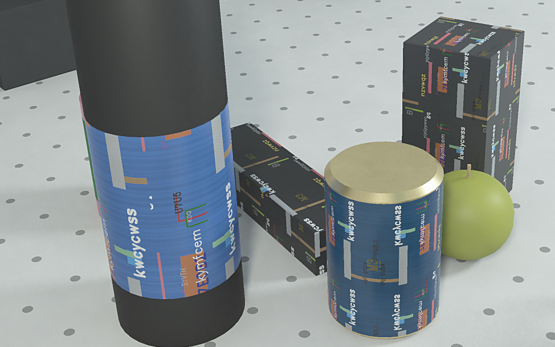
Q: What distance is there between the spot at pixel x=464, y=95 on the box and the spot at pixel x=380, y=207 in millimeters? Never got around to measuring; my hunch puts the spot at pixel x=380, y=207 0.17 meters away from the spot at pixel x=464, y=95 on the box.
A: 162 mm
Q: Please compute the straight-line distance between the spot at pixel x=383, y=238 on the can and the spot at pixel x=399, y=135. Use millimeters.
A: 301 mm
